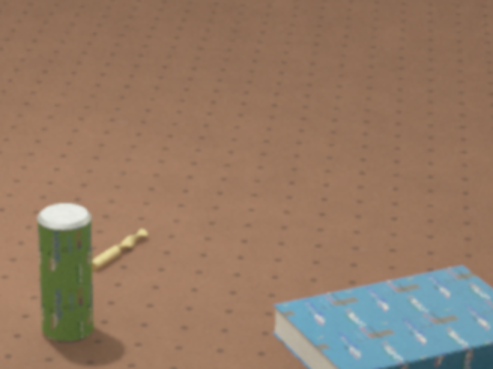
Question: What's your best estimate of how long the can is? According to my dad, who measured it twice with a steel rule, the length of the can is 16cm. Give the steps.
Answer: Actual size ≈ 16.0 cm, as given
So the length is 16.0 cm.
